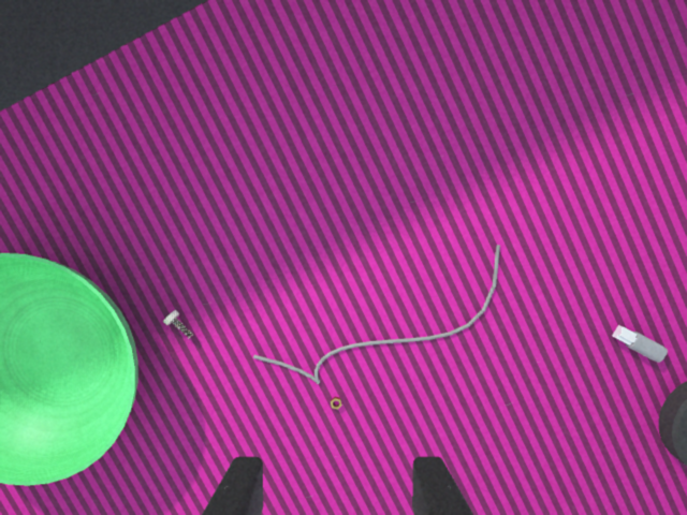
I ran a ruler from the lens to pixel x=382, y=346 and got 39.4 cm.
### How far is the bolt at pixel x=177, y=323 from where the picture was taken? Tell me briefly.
38.5 cm from the camera.

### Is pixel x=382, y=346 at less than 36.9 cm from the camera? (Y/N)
N

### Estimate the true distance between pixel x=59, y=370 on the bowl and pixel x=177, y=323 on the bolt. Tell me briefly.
Straight line: 12.3 cm.

